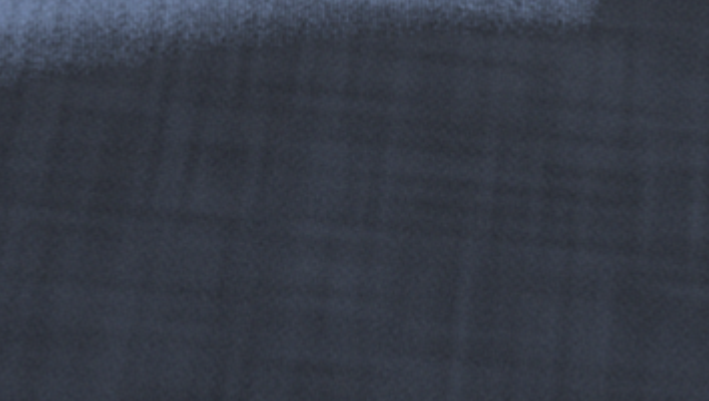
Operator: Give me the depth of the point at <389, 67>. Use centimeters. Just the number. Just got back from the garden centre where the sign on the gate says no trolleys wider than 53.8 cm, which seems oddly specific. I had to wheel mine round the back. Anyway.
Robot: 24.9
